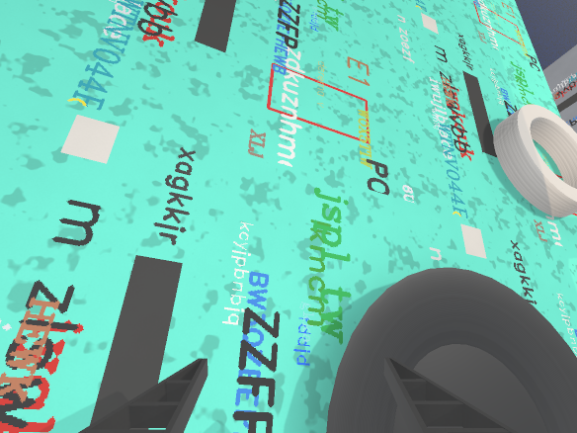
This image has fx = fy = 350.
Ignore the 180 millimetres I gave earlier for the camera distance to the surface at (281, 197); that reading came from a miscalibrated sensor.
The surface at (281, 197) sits 200 millimetres from the camera.
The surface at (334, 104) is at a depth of 252 millimetres.
